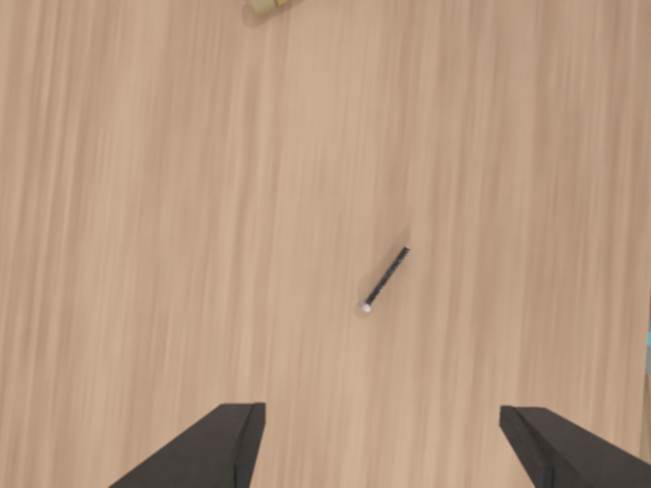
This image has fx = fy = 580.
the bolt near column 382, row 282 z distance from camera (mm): 195
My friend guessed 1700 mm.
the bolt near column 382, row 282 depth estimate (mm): 195
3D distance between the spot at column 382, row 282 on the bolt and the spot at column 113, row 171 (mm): 102
